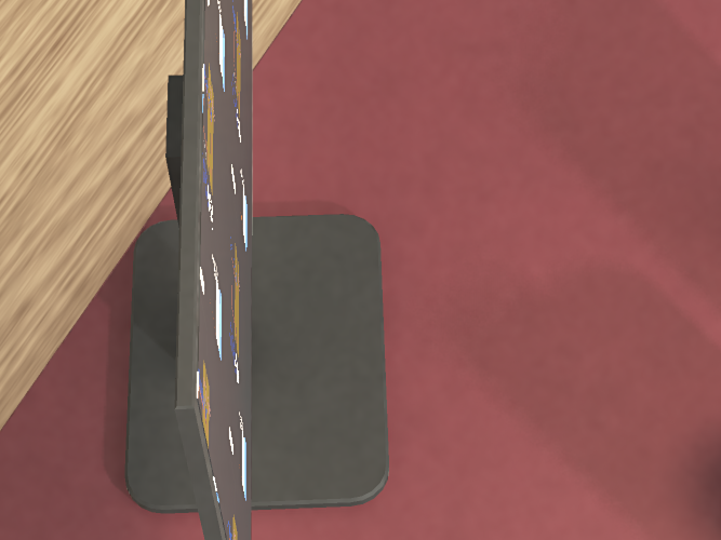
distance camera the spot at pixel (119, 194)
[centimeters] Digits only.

222.4

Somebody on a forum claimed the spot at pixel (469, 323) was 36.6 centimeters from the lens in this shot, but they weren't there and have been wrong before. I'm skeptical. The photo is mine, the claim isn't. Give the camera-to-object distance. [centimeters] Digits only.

129.1

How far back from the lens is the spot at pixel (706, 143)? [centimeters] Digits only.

136.5

